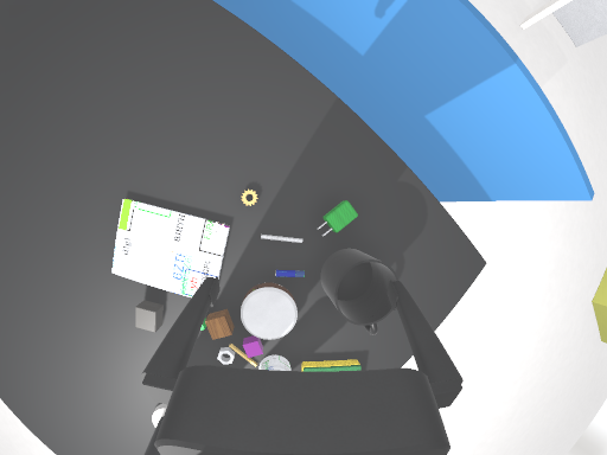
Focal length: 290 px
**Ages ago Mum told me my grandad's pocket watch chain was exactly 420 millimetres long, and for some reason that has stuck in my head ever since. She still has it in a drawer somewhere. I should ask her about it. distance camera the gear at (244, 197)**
410 millimetres

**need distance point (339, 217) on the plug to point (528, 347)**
1745 millimetres

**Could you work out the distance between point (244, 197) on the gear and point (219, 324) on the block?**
193 millimetres

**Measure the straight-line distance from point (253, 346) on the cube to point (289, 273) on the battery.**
131 millimetres

